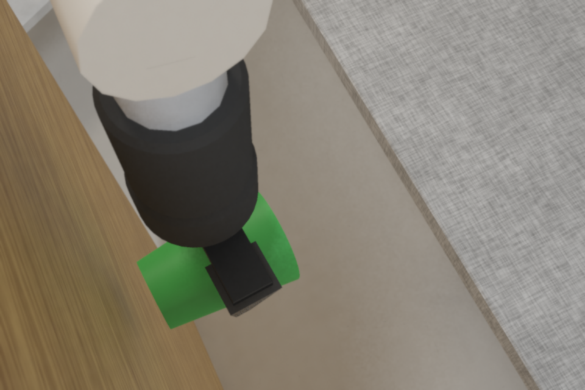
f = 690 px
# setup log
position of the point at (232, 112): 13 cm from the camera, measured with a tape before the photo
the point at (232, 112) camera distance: 13 cm
